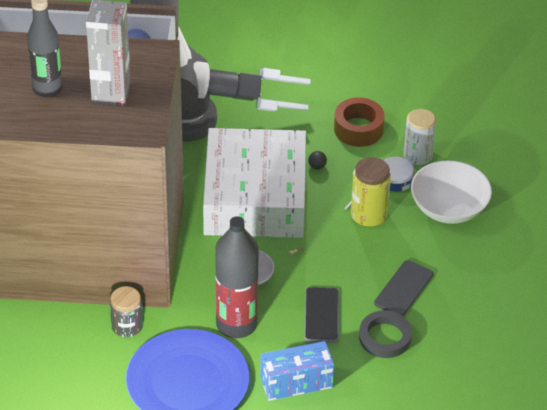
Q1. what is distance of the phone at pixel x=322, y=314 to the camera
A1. The depth is 4.08 m.

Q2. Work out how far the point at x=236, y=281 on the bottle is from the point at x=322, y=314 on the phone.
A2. Estimated: 0.26 m.

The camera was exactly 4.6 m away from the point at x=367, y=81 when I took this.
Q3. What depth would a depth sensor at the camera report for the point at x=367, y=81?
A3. It's 4.6 m away.

